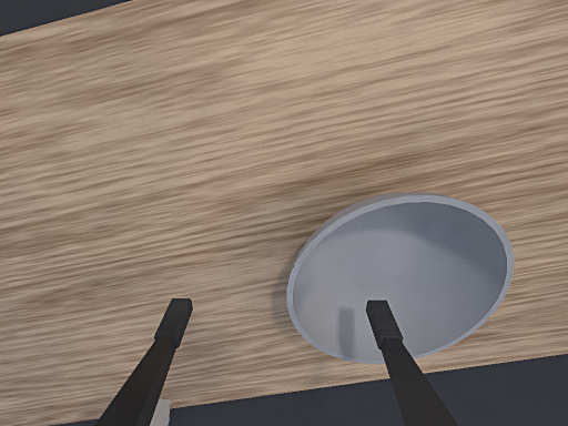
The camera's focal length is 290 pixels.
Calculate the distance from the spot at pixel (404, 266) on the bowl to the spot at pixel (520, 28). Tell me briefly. It's about 12 centimetres.
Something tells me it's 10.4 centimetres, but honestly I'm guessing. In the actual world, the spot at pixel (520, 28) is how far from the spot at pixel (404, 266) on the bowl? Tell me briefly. Roughly 12 centimetres in a straight line.
